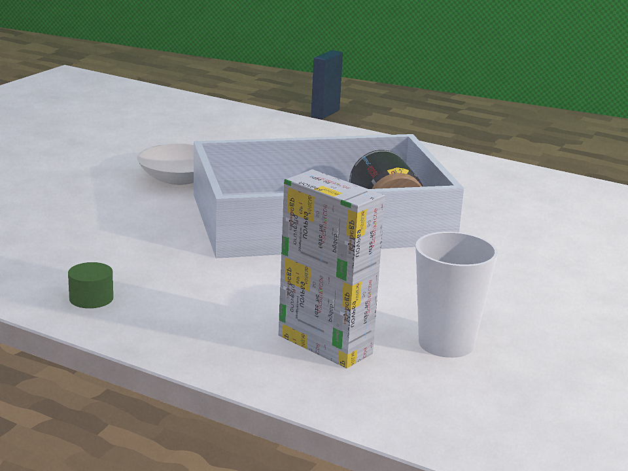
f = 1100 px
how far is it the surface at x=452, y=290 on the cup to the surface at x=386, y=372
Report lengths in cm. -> About 10.2 centimetres.
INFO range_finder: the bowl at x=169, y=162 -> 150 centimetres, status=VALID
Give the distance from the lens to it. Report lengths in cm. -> 150 centimetres.
